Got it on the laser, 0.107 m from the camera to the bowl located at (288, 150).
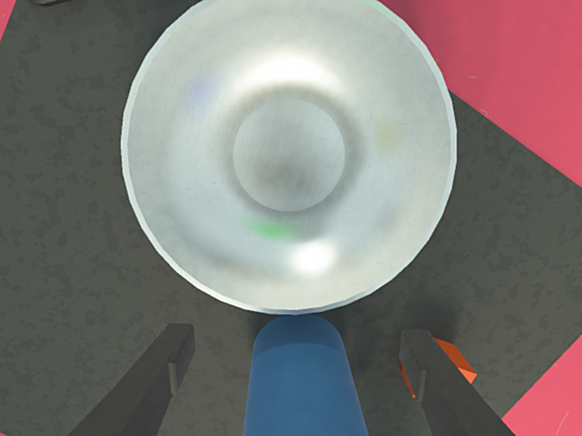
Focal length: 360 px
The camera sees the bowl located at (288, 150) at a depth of 0.107 m.
